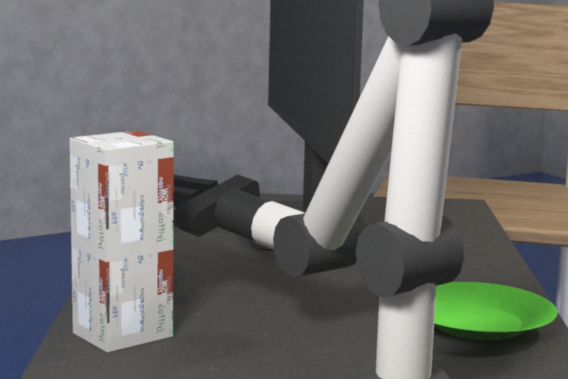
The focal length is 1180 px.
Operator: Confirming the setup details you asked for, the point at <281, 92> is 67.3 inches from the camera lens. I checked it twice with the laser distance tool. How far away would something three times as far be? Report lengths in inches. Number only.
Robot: 201.9
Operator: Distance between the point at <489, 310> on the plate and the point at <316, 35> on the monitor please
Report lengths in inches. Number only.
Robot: 16.6
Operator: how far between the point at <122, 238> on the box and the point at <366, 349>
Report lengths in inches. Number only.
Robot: 10.3
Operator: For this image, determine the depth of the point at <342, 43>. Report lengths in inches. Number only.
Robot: 52.3
